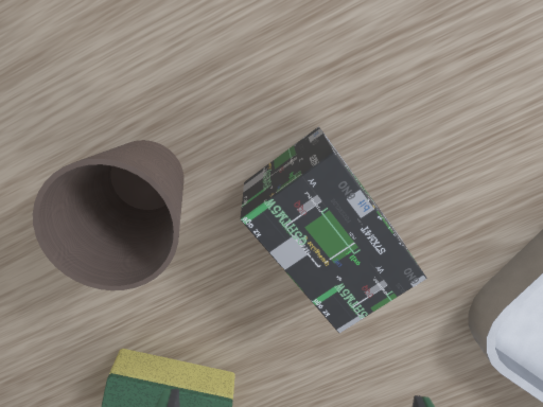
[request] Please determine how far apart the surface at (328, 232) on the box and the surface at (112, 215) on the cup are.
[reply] about 5.9 inches
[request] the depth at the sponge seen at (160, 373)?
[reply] about 14.5 inches
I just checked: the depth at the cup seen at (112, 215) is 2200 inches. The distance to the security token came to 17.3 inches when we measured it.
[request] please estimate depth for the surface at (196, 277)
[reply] about 14.2 inches
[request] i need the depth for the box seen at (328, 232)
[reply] about 10.7 inches
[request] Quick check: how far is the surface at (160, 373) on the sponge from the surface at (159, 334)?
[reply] about 1.2 inches
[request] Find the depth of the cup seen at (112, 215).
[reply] 2200 inches can't be right. It looks like about 12.4 inches.
